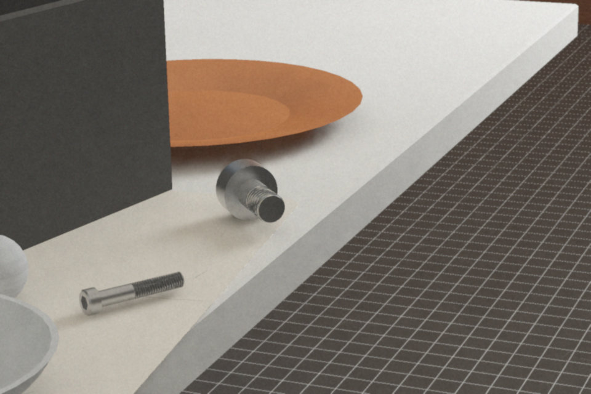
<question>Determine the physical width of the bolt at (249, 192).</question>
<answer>Probably around 3 cm.</answer>
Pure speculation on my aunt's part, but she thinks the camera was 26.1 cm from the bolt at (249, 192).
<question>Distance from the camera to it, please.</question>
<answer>It's 85.3 cm away.</answer>
